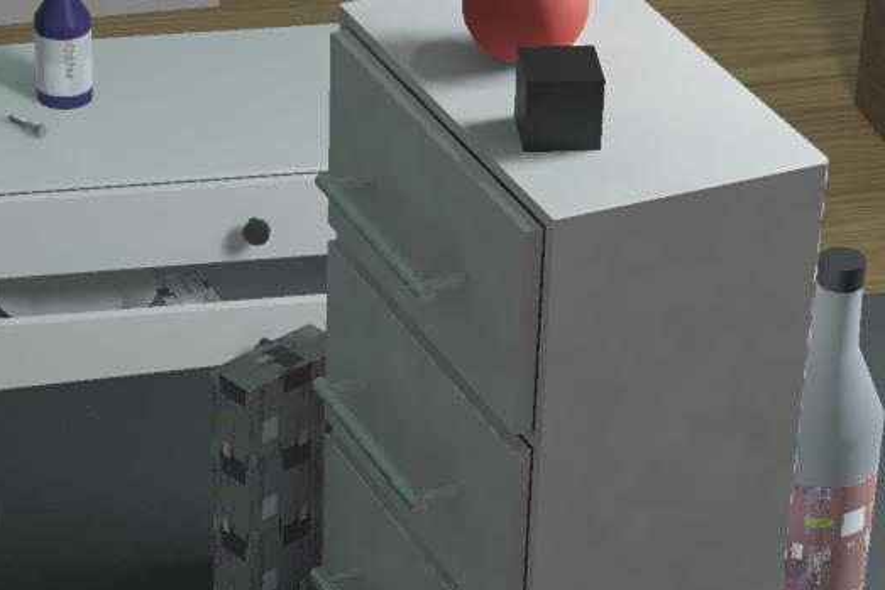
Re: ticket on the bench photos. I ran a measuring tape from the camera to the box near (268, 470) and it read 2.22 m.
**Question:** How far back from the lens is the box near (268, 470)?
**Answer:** 2.22 m

